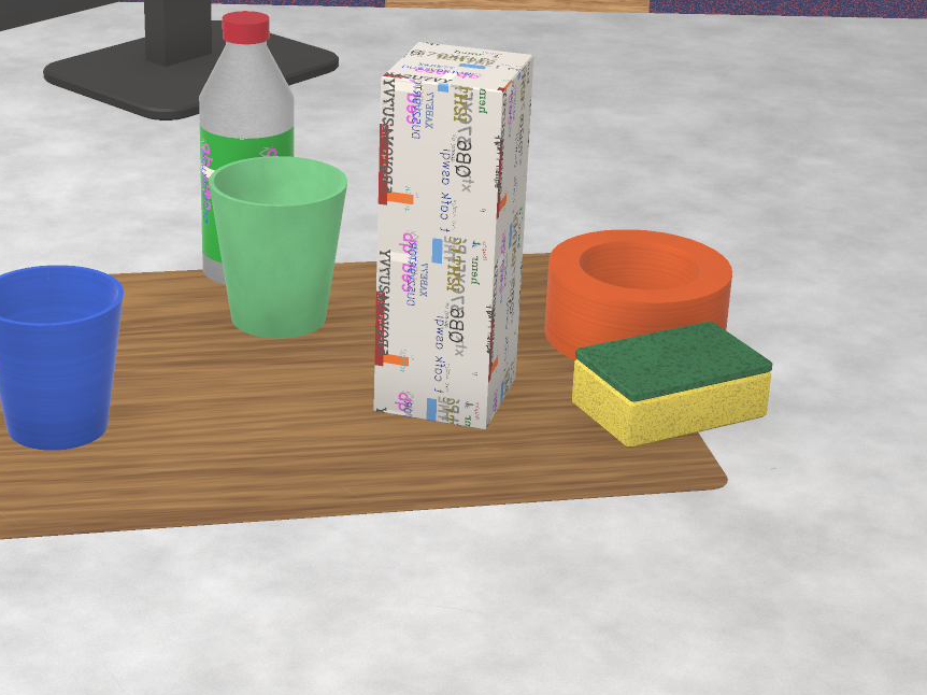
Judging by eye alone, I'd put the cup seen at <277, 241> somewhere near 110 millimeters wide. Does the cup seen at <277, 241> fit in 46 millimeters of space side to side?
No
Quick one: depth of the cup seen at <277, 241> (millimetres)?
1153 millimeters
